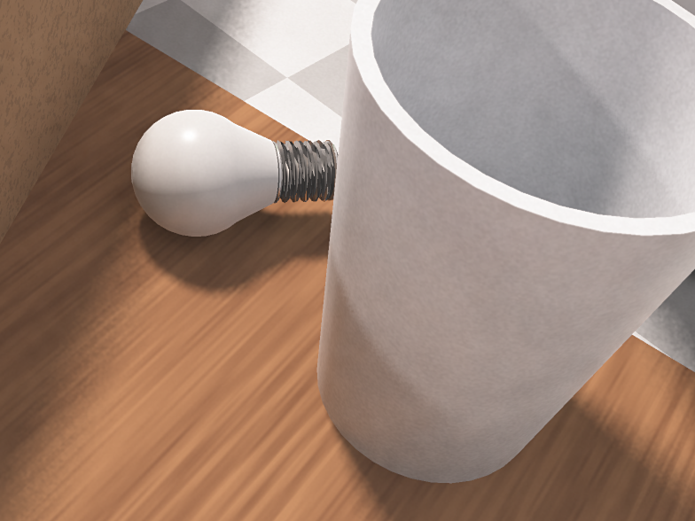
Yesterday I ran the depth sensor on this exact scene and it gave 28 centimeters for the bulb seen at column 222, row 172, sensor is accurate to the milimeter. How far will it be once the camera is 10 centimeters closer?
That would be 18 centimeters.
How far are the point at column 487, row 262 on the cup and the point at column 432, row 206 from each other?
It comes to 1.5 centimeters.
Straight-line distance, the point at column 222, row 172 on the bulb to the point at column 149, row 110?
6.9 centimeters
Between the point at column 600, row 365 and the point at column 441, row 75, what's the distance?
I get 7.8 centimeters.
